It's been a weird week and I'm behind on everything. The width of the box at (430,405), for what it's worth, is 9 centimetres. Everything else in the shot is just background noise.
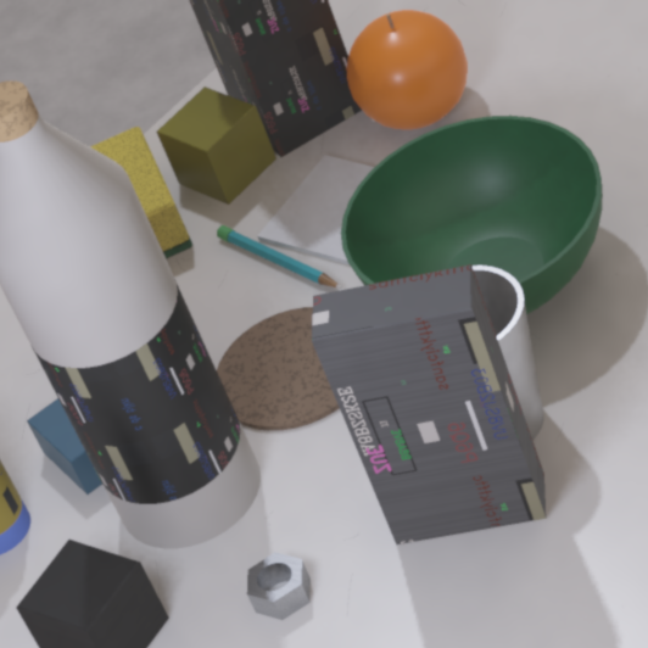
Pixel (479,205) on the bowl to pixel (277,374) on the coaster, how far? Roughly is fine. 16 centimetres
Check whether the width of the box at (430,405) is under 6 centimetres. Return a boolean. false
